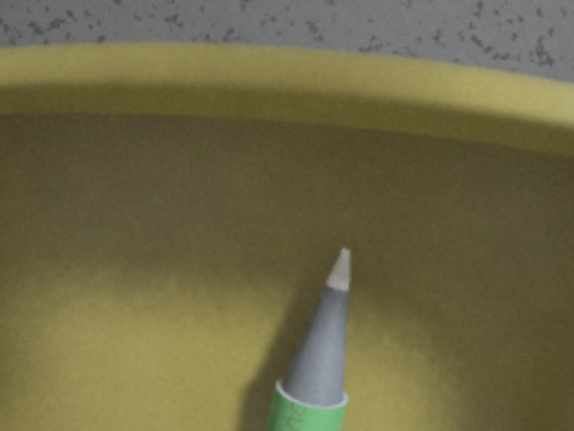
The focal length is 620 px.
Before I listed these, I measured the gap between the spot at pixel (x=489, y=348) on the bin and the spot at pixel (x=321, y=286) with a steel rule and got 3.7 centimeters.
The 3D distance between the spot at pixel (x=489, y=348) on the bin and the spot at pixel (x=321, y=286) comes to 3.7 centimeters.
